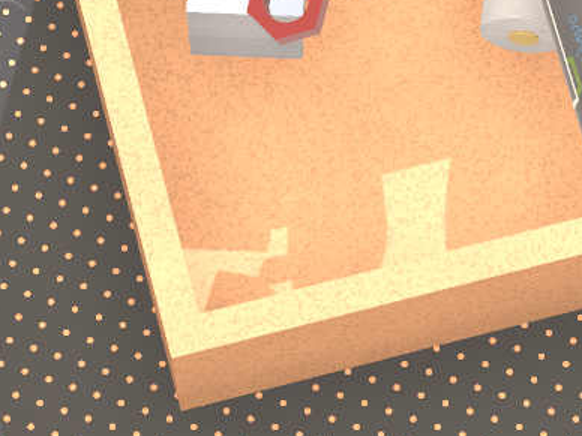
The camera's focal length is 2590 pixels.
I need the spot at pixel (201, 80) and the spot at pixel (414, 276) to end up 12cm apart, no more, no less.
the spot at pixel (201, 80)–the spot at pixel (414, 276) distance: 14.4cm
